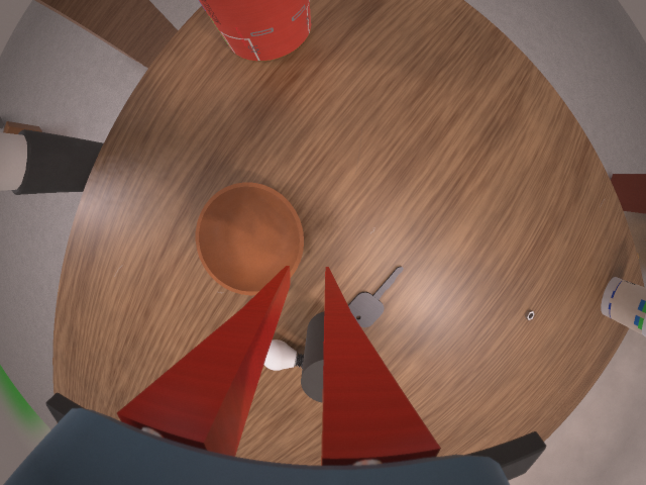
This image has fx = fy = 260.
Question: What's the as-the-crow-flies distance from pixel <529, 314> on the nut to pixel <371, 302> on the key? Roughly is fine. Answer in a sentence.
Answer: Going straight from pixel <529, 314> on the nut to pixel <371, 302> on the key covers 7 inches.

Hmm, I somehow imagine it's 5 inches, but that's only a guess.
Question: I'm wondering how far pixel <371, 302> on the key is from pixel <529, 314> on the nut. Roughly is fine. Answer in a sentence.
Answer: Between pixel <529, 314> on the nut and pixel <371, 302> on the key, the distance is 7 inches.

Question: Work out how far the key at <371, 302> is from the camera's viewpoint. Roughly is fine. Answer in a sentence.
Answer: The range from the camera to the key at <371, 302> is 8 inches.

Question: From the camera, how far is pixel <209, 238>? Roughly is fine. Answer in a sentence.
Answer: Measured from the camera, pixel <209, 238> is 8 inches away.

